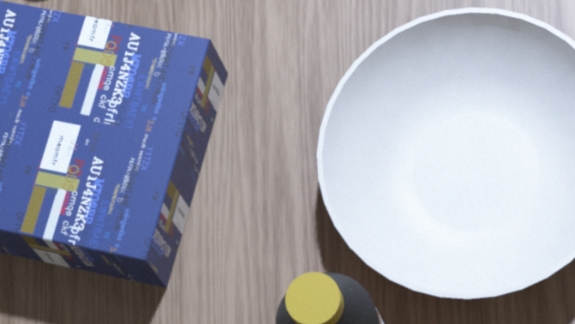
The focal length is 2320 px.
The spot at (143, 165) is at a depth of 139 cm.
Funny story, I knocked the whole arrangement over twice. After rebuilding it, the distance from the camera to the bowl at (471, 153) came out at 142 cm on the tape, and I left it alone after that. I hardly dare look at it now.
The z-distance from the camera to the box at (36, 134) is 141 cm.
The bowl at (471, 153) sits 142 cm from the camera.
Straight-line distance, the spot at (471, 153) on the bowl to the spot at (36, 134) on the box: 27 cm.
